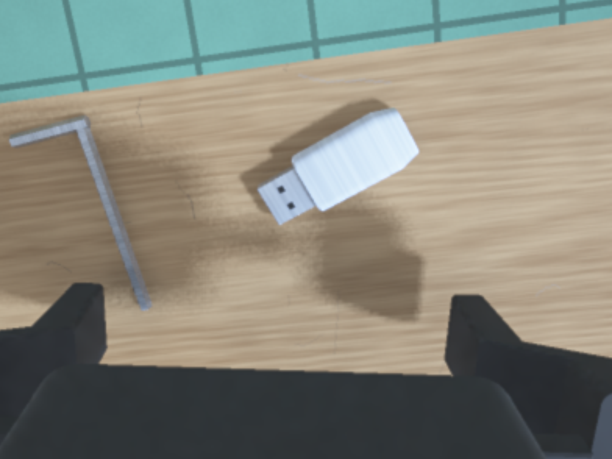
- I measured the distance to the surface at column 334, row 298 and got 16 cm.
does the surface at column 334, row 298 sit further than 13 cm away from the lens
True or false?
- True.
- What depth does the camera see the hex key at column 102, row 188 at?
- 14.4 cm.
